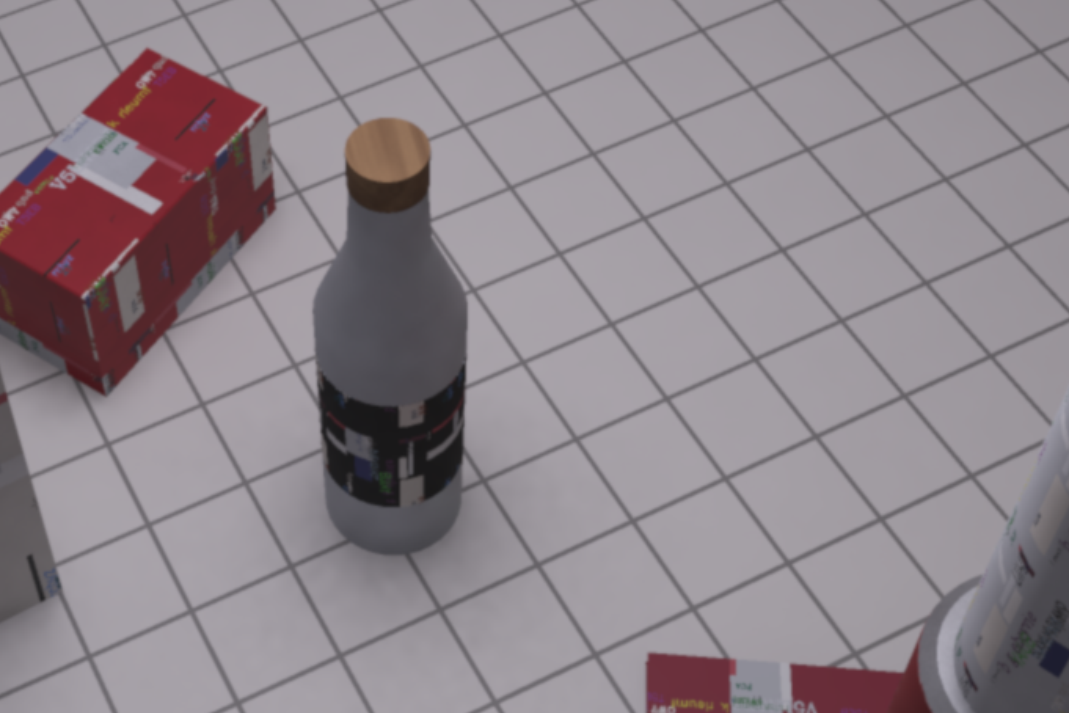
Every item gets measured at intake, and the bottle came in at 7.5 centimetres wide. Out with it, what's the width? 7.5 centimetres
